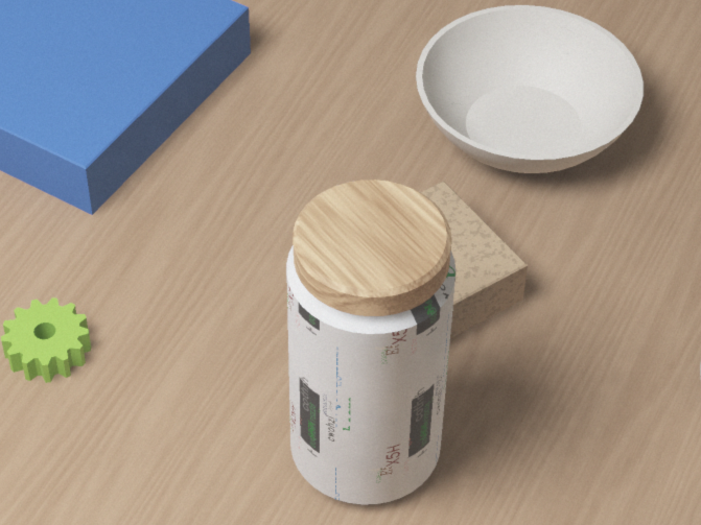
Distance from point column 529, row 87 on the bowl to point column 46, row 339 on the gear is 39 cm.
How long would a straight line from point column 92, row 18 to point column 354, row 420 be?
41.4 cm
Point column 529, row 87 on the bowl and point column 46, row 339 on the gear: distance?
39 cm
